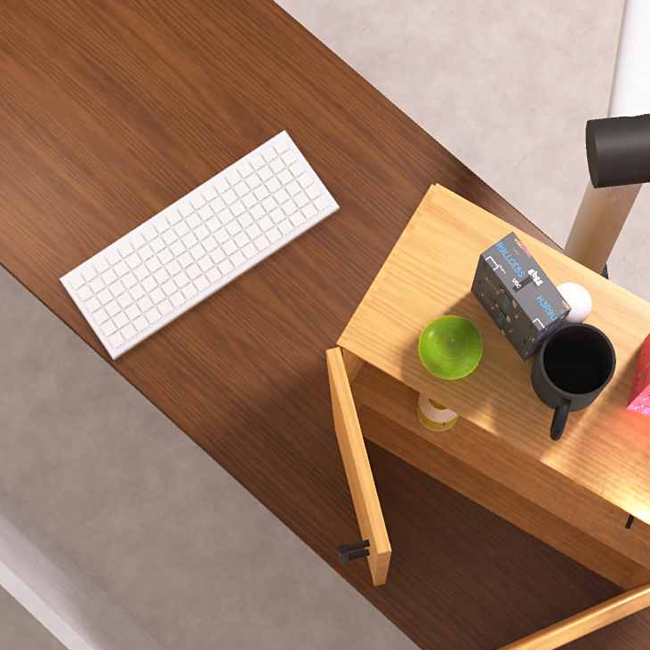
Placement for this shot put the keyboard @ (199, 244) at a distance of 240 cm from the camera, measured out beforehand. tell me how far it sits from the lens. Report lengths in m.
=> 2.4
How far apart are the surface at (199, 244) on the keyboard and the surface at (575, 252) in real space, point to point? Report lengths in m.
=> 0.55
